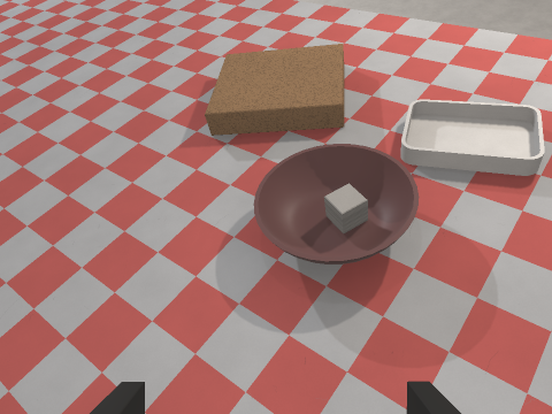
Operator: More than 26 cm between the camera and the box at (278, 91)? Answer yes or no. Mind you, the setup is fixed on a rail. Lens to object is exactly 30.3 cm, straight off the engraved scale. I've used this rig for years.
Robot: Yes
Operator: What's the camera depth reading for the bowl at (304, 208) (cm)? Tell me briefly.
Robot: 24.5 cm from the camera.
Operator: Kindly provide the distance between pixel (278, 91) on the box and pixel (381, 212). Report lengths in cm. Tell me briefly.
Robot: Straight line: 12.1 cm.
